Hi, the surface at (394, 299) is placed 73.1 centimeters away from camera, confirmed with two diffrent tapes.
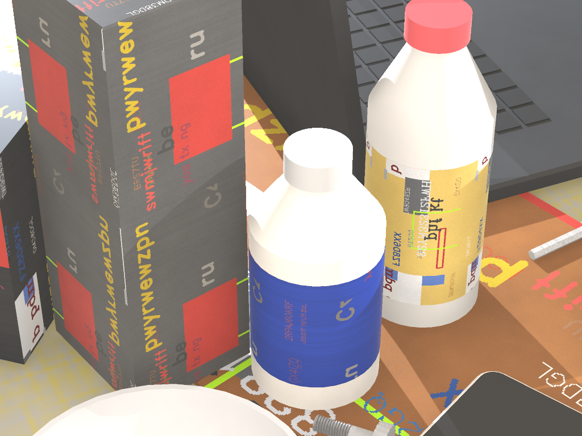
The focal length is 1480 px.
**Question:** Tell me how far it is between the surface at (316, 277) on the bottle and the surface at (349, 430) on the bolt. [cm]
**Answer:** 7.5 centimeters

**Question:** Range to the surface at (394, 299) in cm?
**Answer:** 73.1 centimeters

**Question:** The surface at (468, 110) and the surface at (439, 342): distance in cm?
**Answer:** 12.6 centimeters

